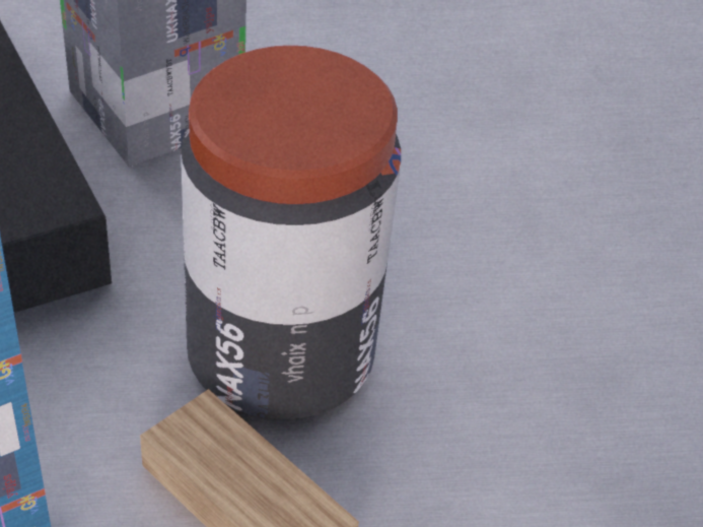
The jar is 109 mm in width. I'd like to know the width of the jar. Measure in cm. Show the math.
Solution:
Real span = 10.9 cm (as stated)
No estimate is needed, so the answer is 10.9 cm.
